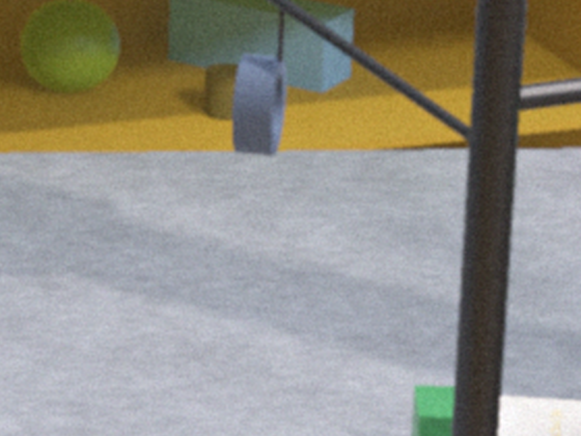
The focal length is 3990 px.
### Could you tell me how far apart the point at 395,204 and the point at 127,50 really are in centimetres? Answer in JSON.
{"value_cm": 83}

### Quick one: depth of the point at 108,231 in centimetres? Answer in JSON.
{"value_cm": 262}

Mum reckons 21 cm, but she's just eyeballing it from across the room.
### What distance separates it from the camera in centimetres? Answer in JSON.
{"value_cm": 262}

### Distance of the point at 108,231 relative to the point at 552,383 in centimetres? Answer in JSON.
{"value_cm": 36}

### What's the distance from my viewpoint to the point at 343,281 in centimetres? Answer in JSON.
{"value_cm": 255}

